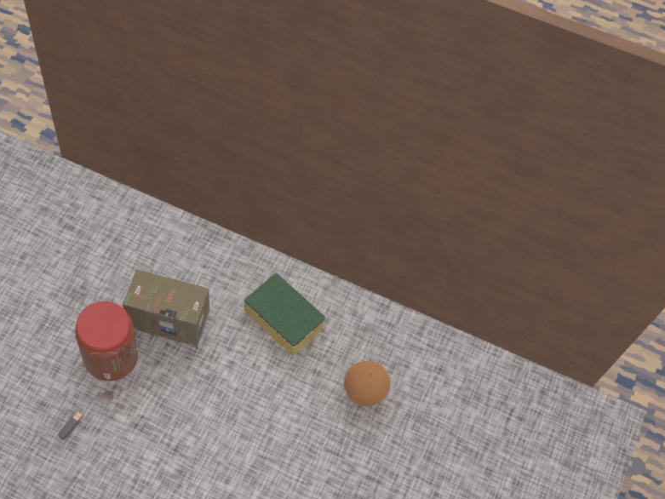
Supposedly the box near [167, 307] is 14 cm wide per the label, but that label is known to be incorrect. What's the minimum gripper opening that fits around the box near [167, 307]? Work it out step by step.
Distance ≈ 146.5 cm
Opposite edges: (126, 296), (206, 318)
Size in pixels = √((206 - 126)² + (318 - 296)²) = 83 px
Focal length ≈ 980 px
Actual size = distance · size in pixels / focal length = 146.5 · 83 / 980 = 12.4 cm
